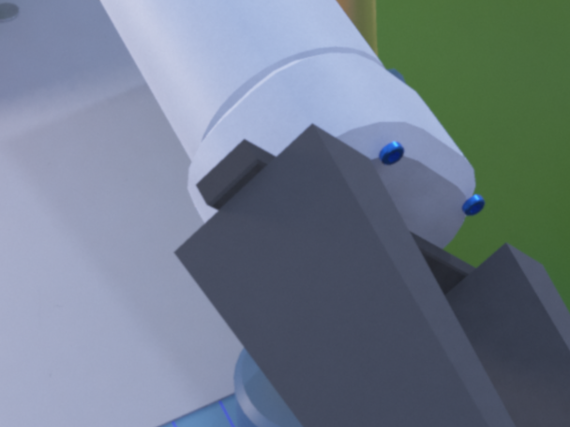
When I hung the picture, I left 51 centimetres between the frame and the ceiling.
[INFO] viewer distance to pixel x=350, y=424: 21.1 centimetres.
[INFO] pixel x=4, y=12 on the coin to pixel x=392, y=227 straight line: 73.2 centimetres.
